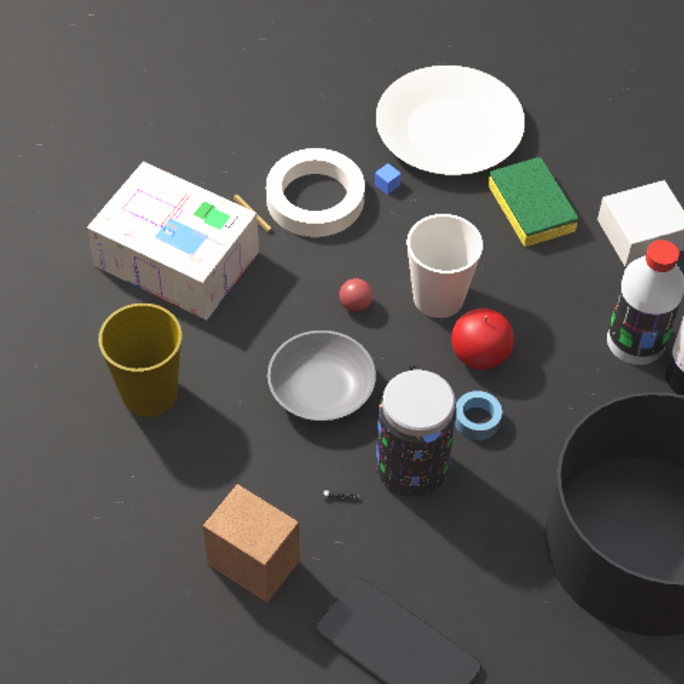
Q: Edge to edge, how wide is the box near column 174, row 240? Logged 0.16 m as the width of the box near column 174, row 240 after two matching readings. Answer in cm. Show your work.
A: Real span ≈ 16.0 cm, as given
Answer: 16.0 cm
